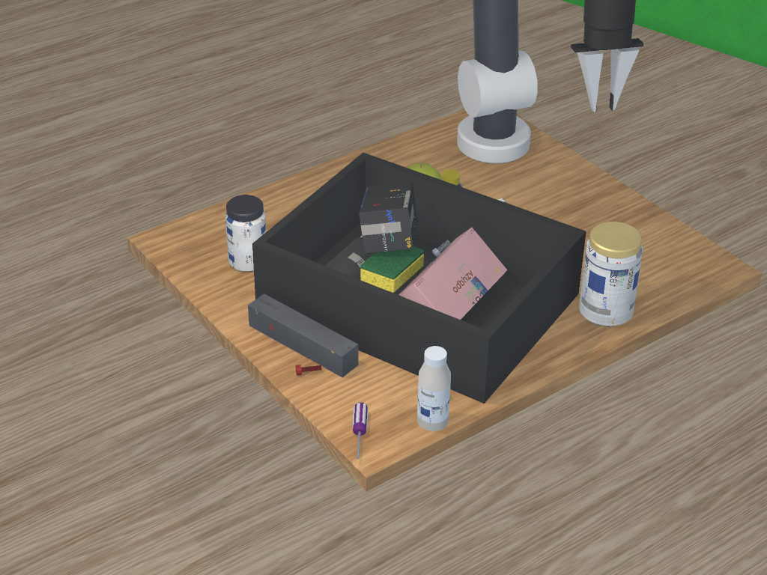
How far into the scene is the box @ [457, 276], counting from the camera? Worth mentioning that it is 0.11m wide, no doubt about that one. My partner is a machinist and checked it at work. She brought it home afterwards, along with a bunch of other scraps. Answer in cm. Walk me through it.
Actual size = 11.0 cm, as given
Edge pixels: (434, 259), (475, 302)
Apparent size = √((475 − 434)² + (302 − 259)²) = 59 px
Focal length ≈ 1420 px
Distance from the camera = focal length × actual size / apparent size = 1420 × 11.0 / 59 = 264.7 cm
